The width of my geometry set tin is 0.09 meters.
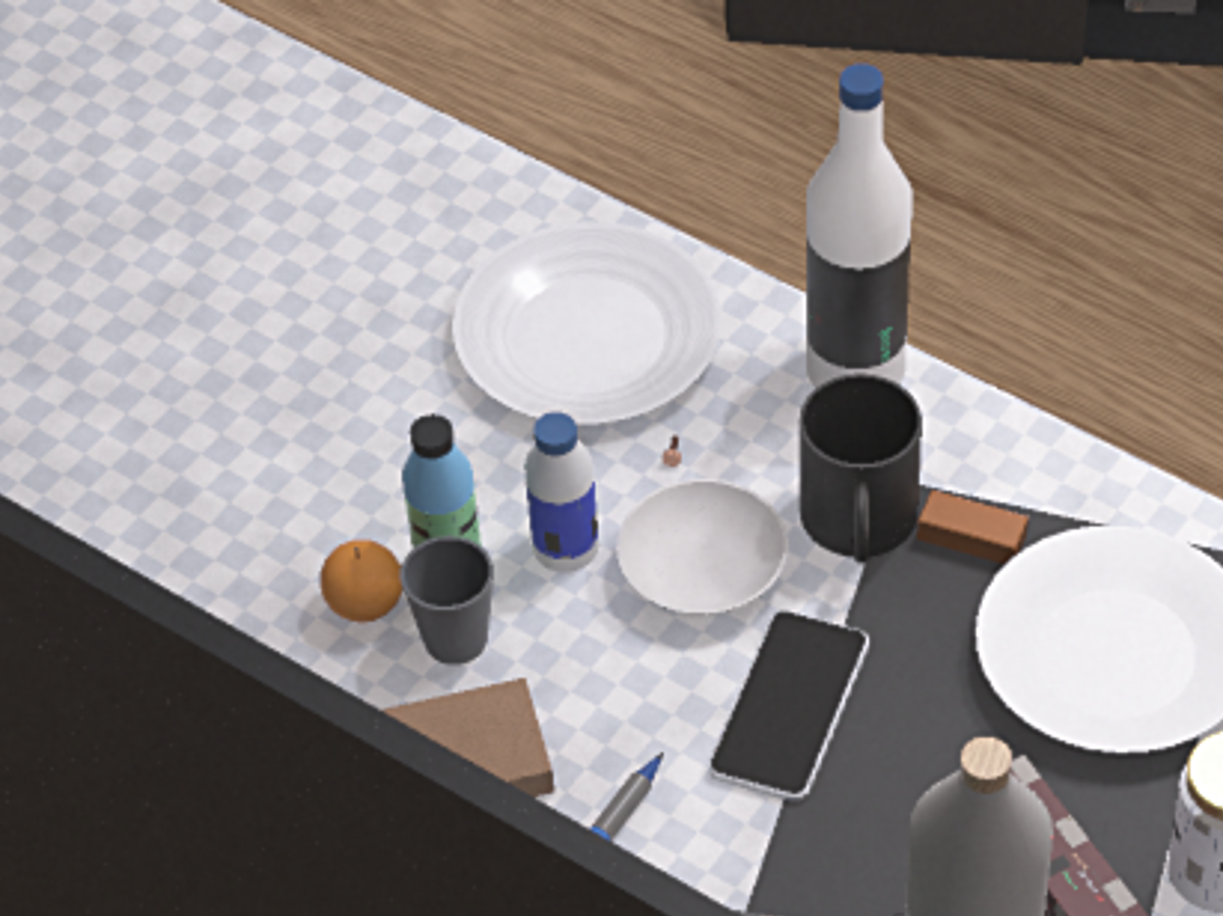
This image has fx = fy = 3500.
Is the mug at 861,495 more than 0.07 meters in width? Yes
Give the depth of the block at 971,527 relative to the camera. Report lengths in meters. 2.55 meters
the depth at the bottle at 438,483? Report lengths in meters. 2.45 meters
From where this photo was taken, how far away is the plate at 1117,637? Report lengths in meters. 2.52 meters
